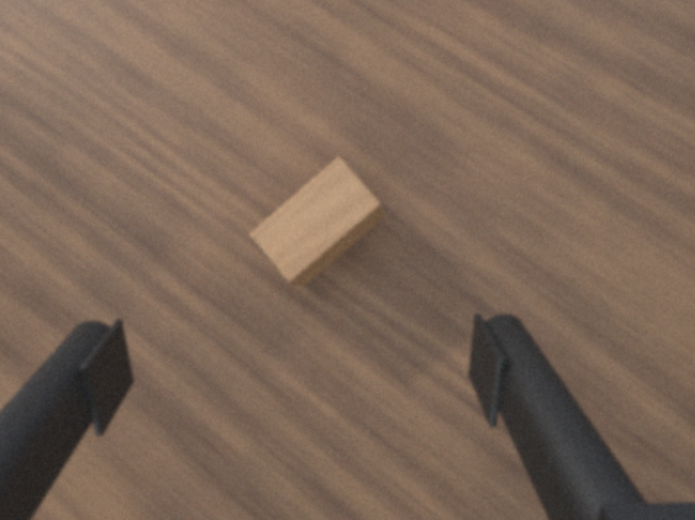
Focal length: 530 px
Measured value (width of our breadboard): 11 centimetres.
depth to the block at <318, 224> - 25 centimetres.
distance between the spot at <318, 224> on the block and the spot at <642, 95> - 18 centimetres.
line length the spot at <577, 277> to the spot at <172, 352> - 22 centimetres.
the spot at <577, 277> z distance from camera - 27 centimetres.
